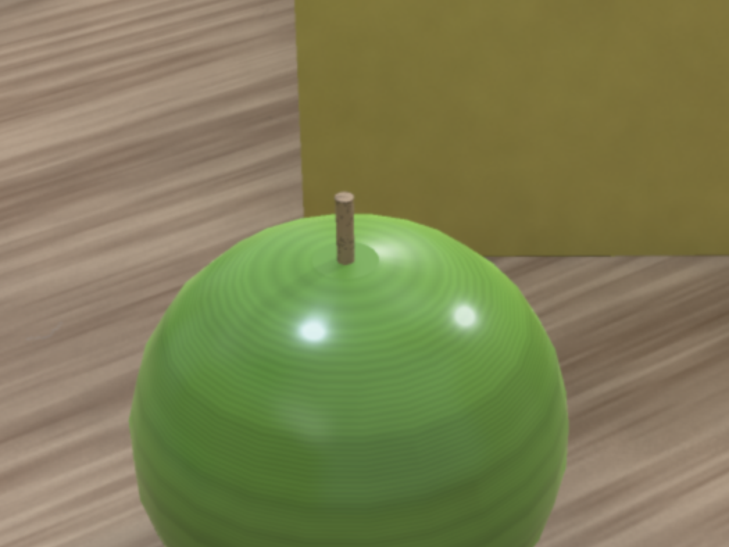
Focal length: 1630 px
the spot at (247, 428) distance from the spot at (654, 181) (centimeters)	13.4
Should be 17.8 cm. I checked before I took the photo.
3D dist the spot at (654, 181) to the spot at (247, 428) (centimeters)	17.8
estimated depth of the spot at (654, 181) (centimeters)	42.3
